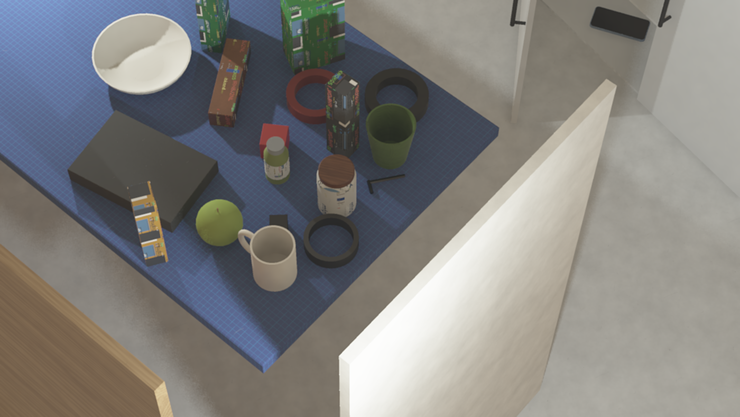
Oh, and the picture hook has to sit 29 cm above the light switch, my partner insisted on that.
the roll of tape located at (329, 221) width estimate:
9 cm
